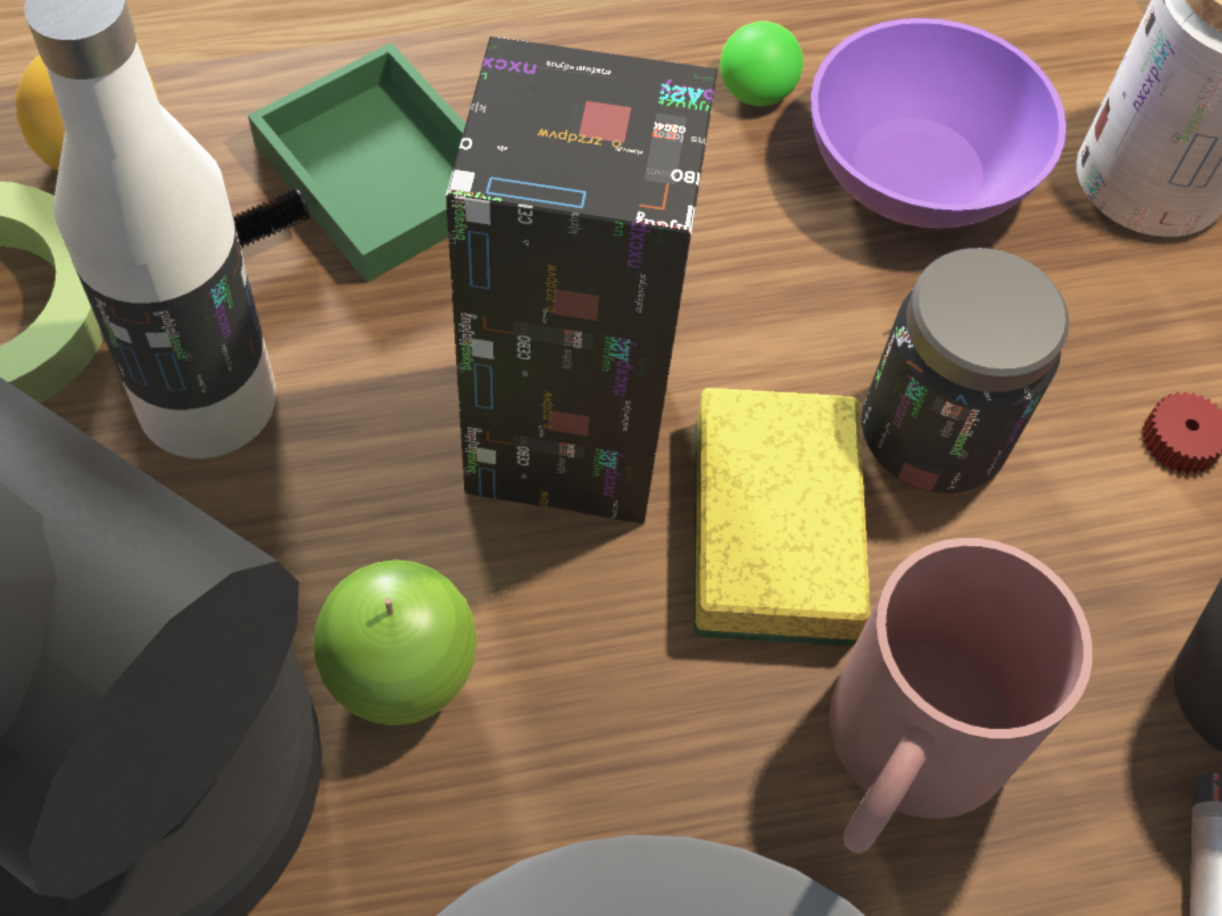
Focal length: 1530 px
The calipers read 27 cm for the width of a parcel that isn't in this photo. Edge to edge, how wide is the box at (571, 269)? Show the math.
Distance: about 49.3 cm
Endpoints: (450, 259), (680, 296)
Size in pixels = sqrt((680 - 450)^2 + (296 - 259)^2) = 233 px
Real size = distance * size in pixels / focal length = 49.3 * 233 / 1530 = 7.5 cm
